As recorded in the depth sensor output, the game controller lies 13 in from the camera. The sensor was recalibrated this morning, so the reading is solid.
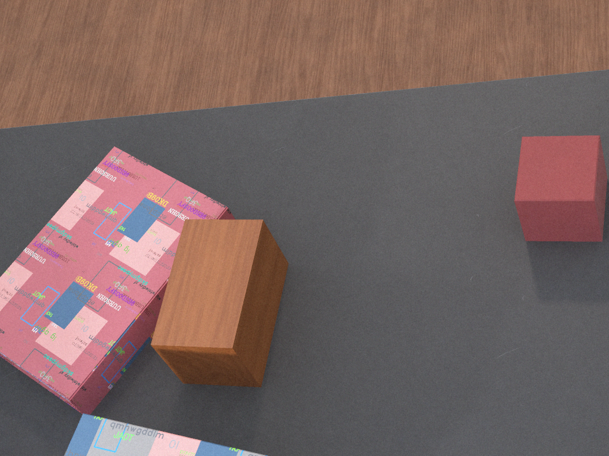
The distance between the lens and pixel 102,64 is 86.4 in.
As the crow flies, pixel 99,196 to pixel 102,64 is 49.9 in.
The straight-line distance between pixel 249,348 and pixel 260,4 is 54.6 in.
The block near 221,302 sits 33.4 in from the camera.
